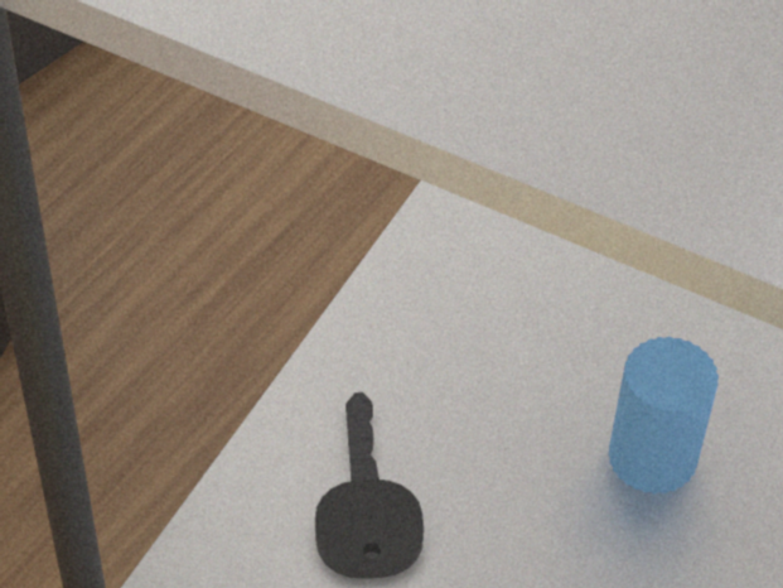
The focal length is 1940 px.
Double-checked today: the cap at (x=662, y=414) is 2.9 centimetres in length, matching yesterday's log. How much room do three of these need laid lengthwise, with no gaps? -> 8.7 centimetres
